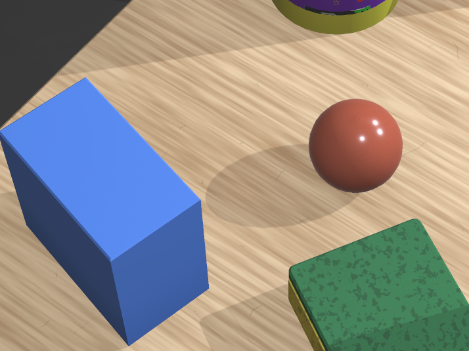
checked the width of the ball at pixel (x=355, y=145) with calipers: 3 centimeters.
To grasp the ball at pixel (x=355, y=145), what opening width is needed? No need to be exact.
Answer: 3 centimeters
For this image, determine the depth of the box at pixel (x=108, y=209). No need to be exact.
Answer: 38 centimeters
